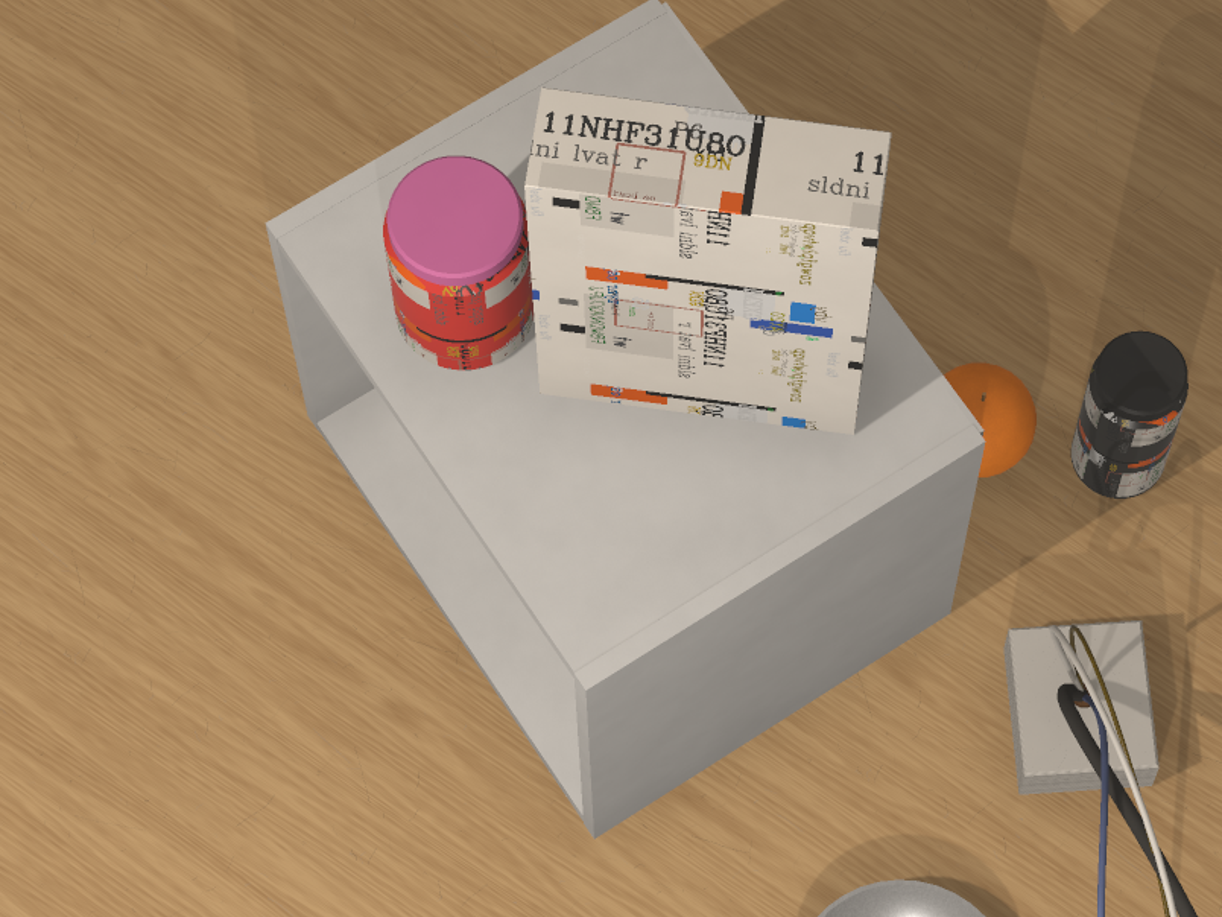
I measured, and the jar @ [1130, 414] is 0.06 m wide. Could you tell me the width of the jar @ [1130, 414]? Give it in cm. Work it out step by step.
Physical span: about 6.0 cm (as stated)
There's nothing to calculate: the width is 6.0 cm.
